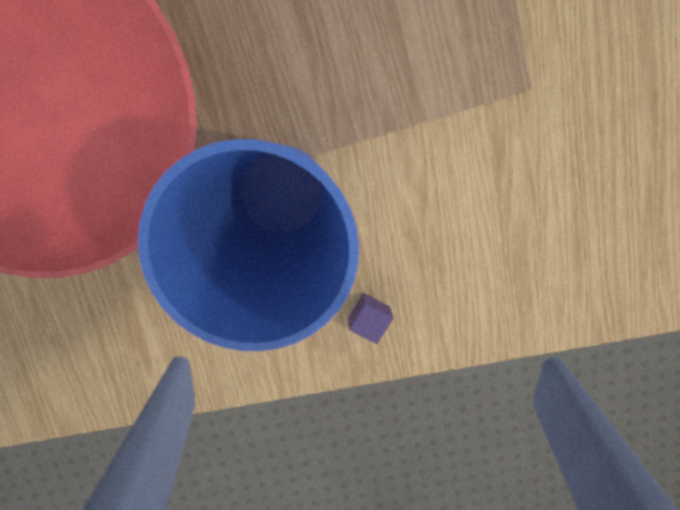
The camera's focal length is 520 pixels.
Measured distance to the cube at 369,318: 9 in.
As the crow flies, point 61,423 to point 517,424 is 41 in.
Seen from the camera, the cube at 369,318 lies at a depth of 9 in.
